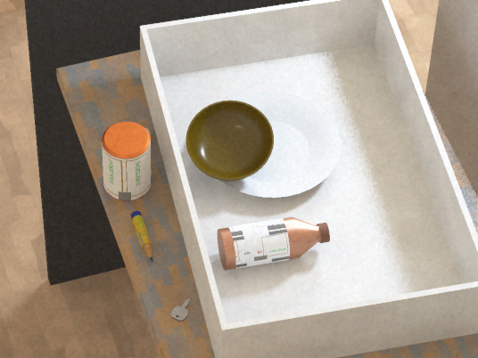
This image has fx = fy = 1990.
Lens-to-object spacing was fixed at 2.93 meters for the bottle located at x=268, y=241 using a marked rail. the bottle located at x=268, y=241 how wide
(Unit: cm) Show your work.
Depth = 293.0 cm, as given
Edge pixels: (270, 220), (277, 261)
Apparent size = sqrt((277 - 270)**2 + (261 - 220)**2) = 42 px
Actual size = depth * apparent size / focal length = 293.0 * 42 / 1990 = 6.2 cm
